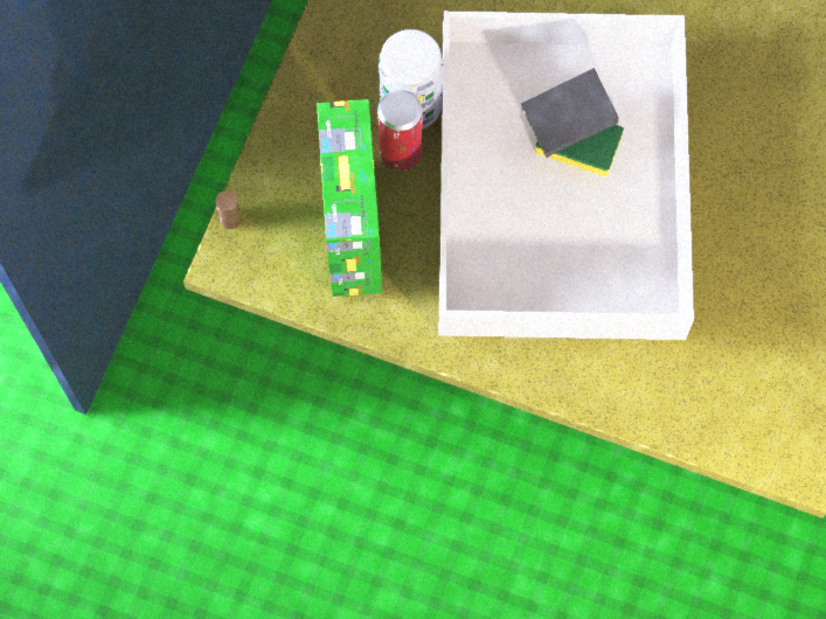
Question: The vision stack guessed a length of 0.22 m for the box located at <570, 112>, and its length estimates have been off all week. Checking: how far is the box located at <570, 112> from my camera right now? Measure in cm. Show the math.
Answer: Real size ≈ 10.1 cm
Opposite edges: (532, 131), (607, 94)
Apparent size = √((607 − 532)² + (131 − 94)²) = 84 px
Focal length ≈ 2030 px
Depth = focal length × real size ÷ apparent size = 2030 × 10.1 ÷ 84 = 244.1 cm
